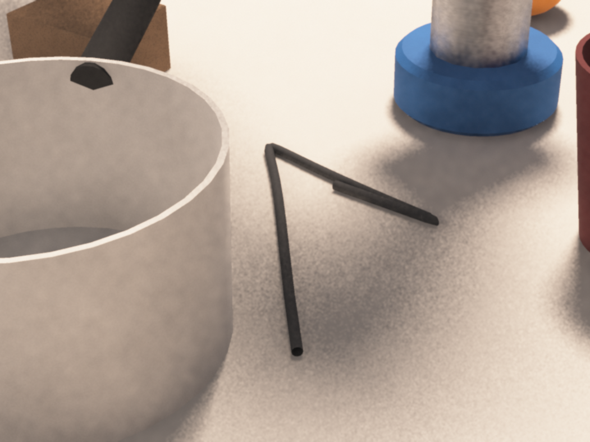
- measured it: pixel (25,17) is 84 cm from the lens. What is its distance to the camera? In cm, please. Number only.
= 84
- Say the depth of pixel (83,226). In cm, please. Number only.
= 69.3
